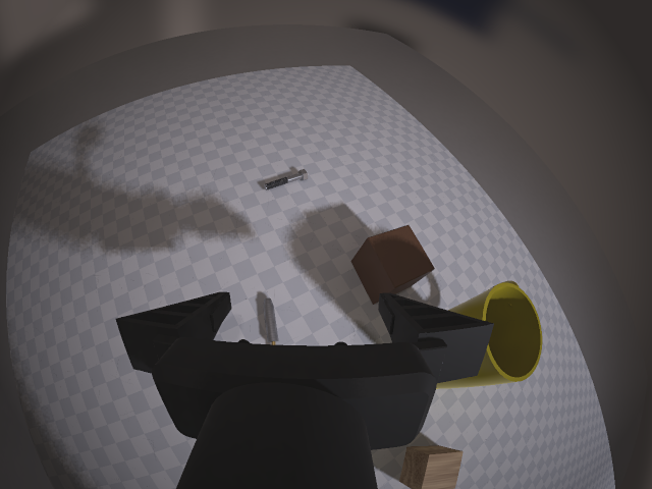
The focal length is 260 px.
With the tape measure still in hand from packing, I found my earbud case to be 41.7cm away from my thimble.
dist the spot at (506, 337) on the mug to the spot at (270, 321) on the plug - 20.6cm
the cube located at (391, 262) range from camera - 21.3cm
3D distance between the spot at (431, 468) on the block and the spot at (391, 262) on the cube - 18.3cm
